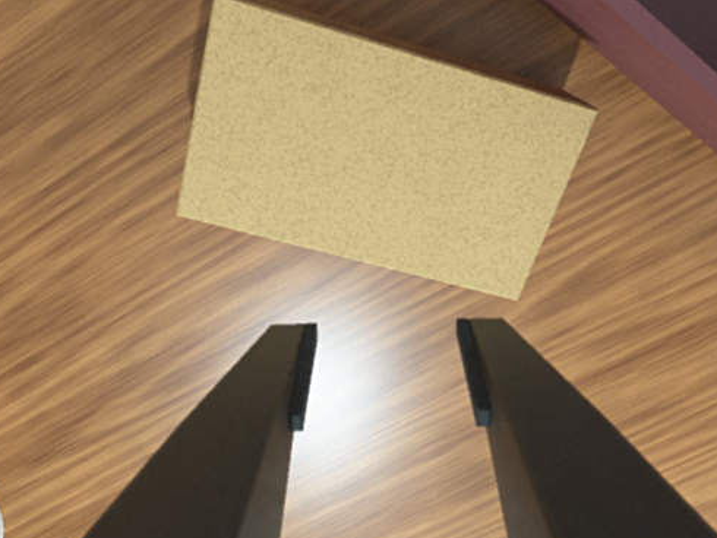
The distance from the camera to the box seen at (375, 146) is 19.5 centimetres.
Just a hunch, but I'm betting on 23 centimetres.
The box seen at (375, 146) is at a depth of 19.5 centimetres.
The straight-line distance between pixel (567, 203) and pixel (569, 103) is 5.9 centimetres.
